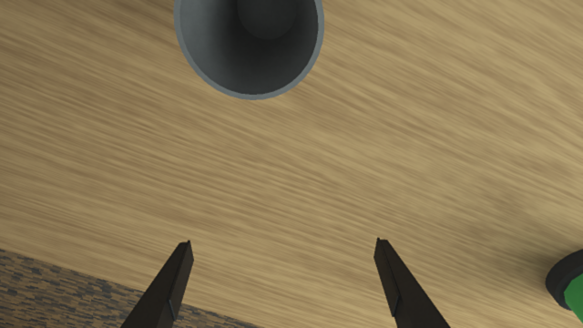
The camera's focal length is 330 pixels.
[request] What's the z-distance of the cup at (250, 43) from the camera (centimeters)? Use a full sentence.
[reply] The depth of the cup at (250, 43) is 24.4 cm.
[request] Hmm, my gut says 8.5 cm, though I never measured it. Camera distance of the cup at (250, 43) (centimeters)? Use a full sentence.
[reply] The z-distance from the camera to the cup at (250, 43) is 24.4 cm.
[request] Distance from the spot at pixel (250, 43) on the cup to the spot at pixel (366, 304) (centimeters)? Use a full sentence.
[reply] Going straight from the spot at pixel (250, 43) on the cup to the spot at pixel (366, 304) covers 34.5 cm.
